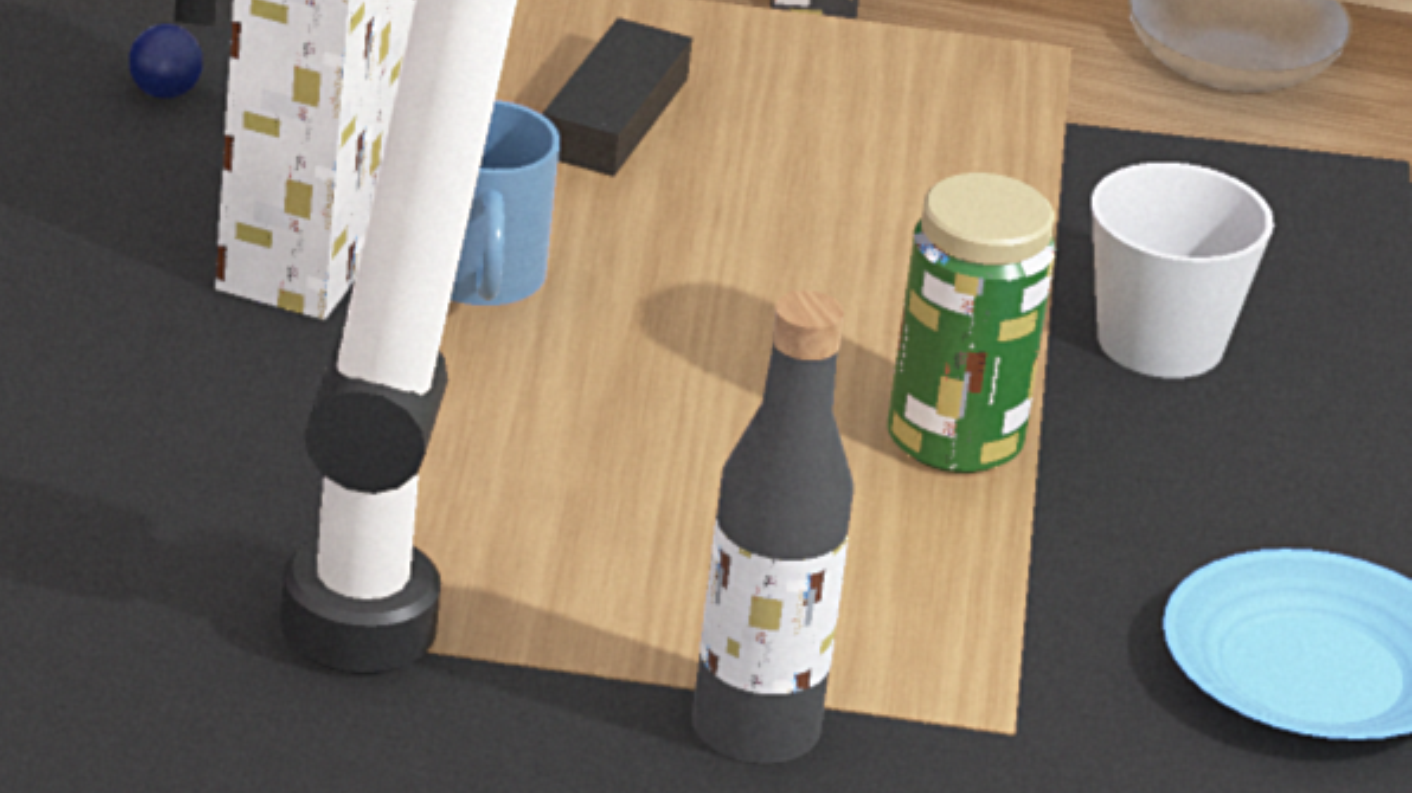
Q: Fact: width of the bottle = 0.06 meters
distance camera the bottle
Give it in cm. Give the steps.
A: Real span = 6.0 cm (as stated)
Endpoints: (715, 518), (847, 534)
Apparent span = sqrt((847 - 715)^2 + (534 - 518)^2) = 133 px
Focal length ≈ 6010 px
Depth = focal length * real span / apparent span = 6010 * 6.0 / 133 = 271.1 cm
